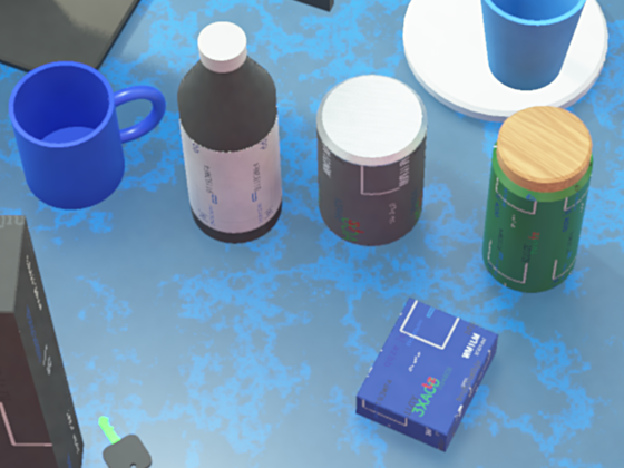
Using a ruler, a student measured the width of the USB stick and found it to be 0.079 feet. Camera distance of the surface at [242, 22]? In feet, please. approx. 5 feet
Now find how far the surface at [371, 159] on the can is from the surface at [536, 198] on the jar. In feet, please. approx. 0.4 feet
